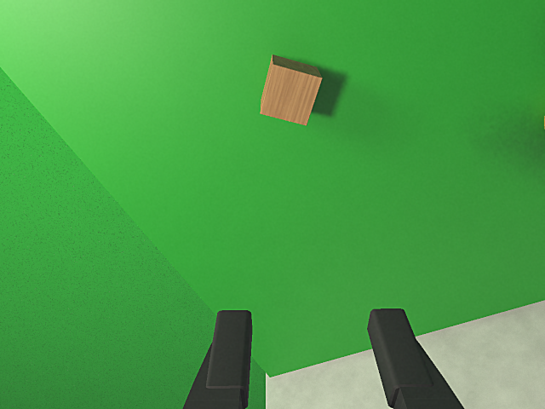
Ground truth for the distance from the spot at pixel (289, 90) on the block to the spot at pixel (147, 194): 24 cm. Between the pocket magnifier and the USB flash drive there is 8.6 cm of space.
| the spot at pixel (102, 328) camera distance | 163.1 cm |
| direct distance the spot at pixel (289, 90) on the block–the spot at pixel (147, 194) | 24 cm |
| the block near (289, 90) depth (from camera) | 34.1 cm |
